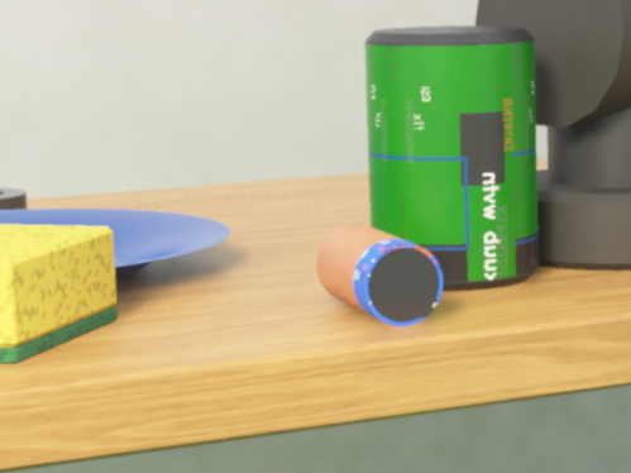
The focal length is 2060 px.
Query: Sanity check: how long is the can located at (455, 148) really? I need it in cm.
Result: ~11.1 cm.
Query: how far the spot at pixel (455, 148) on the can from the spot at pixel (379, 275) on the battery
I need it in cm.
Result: ~9.1 cm.
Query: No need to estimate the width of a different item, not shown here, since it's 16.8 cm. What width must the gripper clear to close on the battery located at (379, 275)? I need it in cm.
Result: ~3.2 cm.
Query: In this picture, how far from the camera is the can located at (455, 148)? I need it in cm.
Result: ~87.2 cm.
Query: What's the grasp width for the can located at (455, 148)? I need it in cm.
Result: ~7.2 cm.
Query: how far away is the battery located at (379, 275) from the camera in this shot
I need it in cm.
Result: ~80.4 cm.
